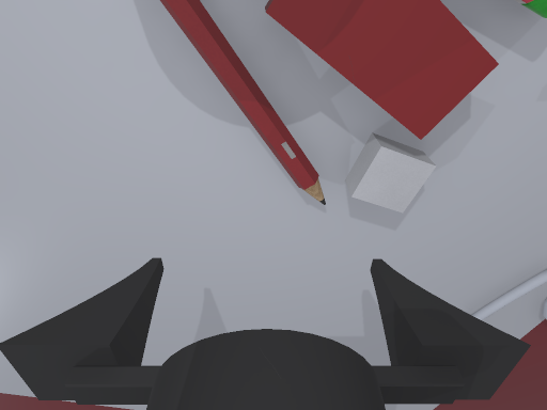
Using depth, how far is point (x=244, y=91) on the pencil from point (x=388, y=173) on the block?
68 mm
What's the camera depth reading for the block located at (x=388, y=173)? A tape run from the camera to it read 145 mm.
145 mm
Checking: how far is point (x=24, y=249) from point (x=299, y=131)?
155 mm
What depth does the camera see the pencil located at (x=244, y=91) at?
127 mm
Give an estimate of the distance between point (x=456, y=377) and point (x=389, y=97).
91 mm
